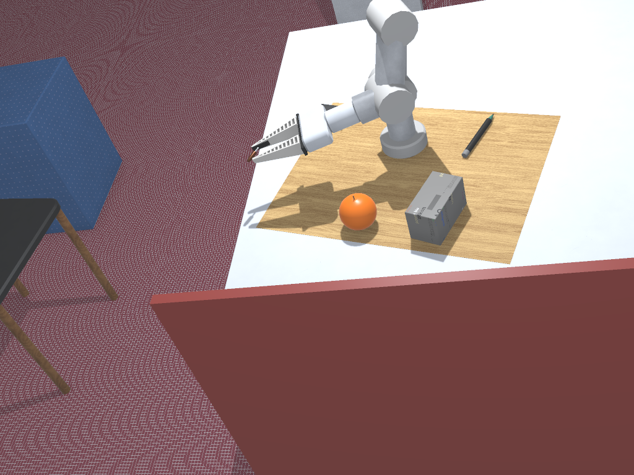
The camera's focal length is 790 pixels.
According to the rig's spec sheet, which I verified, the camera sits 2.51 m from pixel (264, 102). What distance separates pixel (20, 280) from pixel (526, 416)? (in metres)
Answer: 1.52 m
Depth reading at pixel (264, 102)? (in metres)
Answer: 2.51 m
